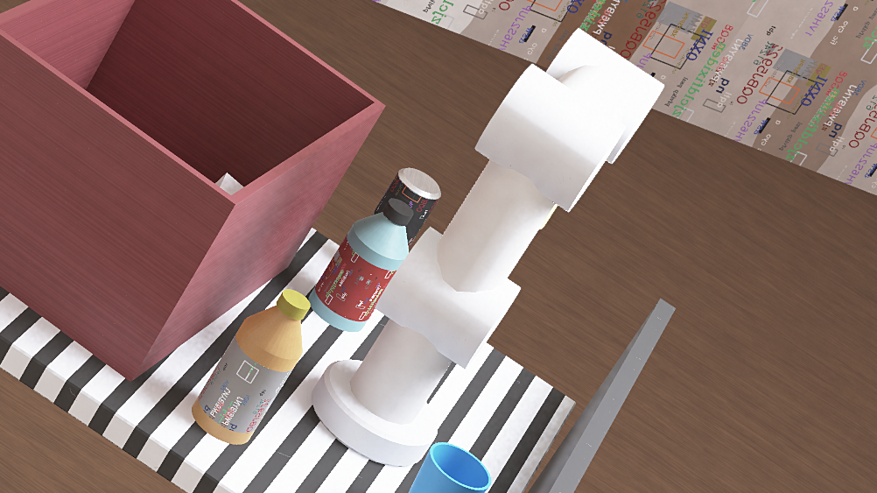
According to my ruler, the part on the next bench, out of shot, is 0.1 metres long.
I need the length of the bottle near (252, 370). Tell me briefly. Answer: Somewhere around 0.16 metres.
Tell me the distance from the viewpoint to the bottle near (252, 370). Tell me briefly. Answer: Depth: 2.88 metres.
